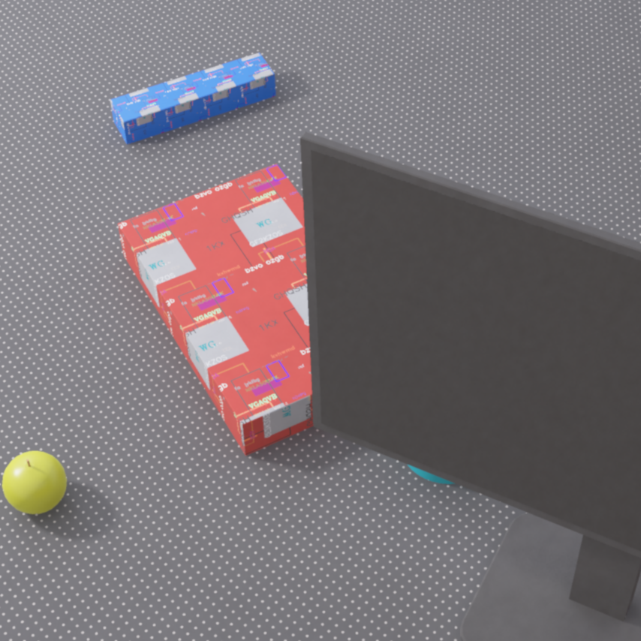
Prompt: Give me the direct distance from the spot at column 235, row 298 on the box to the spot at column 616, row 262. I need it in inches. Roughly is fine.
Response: Roughly 25 inches.

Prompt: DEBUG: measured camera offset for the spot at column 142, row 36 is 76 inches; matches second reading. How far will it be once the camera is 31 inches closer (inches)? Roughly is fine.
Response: Going by the figure you gave, it's 45 inches.

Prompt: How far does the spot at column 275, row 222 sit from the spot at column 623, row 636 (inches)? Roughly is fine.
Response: Straight line: 24 inches.

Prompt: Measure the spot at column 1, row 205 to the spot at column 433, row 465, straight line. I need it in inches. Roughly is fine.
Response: 28 inches

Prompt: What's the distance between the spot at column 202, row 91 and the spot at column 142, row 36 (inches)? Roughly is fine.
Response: 7 inches

